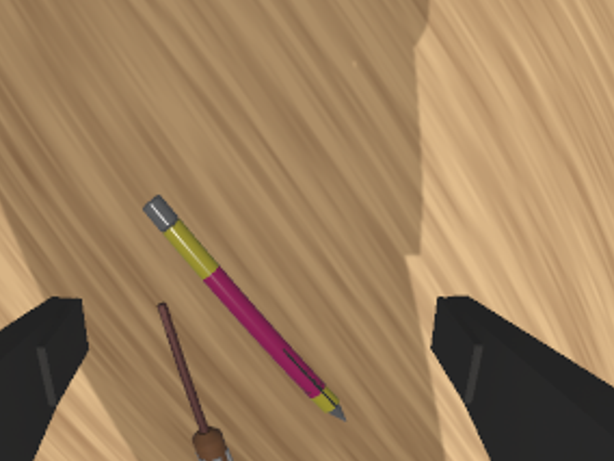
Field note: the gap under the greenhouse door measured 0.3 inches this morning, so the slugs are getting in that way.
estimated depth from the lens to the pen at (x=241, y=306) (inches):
6.6
